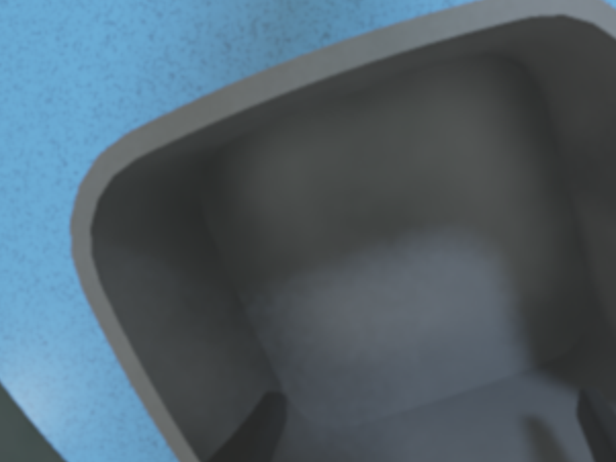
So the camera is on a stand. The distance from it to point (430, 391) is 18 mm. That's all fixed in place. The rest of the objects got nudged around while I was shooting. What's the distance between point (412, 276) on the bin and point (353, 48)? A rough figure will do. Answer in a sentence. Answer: It comes to 10 centimeters.
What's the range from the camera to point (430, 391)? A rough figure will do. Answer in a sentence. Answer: 18 mm can't be right. It looks like about 18 centimeters.
